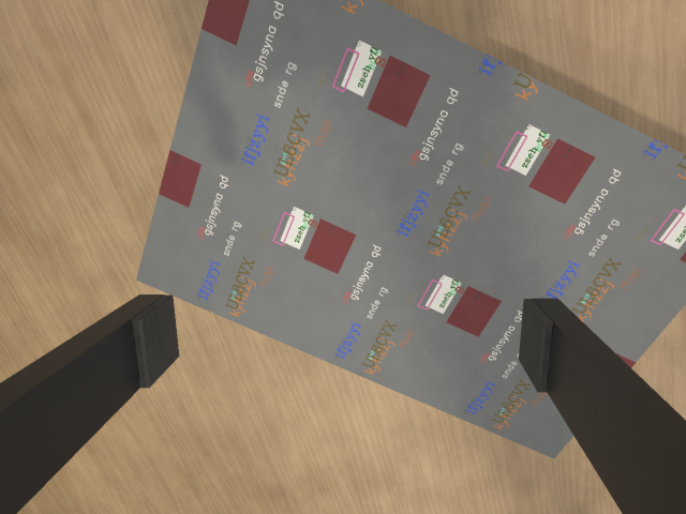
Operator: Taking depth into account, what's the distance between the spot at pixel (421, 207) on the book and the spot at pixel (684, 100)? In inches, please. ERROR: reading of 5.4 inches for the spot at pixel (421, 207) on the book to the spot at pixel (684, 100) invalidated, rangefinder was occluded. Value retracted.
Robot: 5 inches.
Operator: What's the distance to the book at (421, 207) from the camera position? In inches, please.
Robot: 8.2 inches.
